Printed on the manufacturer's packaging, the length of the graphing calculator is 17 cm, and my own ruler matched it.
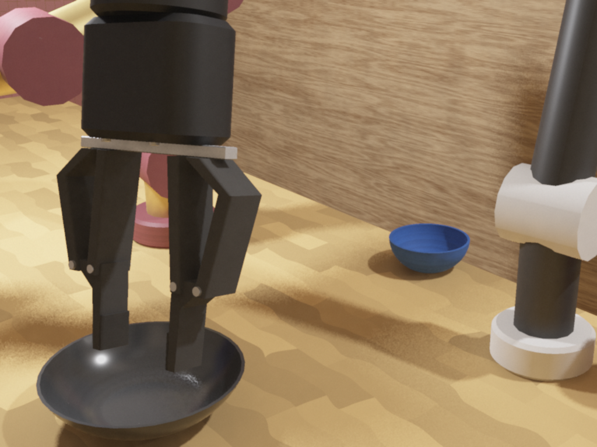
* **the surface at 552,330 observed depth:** 78 cm
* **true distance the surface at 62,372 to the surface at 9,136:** 102 cm
